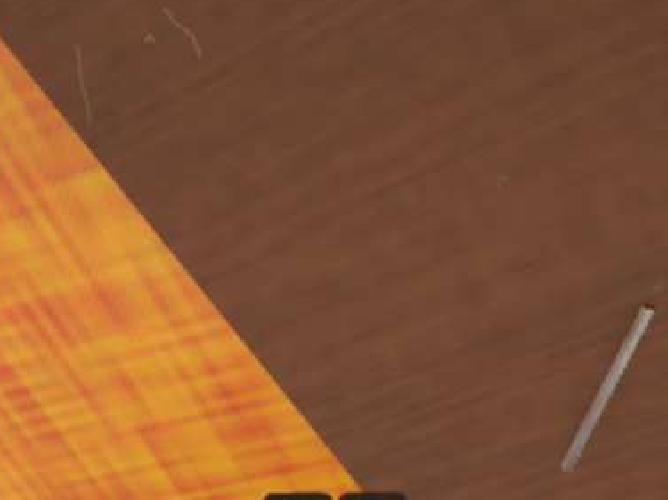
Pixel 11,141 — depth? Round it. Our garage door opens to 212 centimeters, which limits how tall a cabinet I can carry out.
Around 22 centimeters
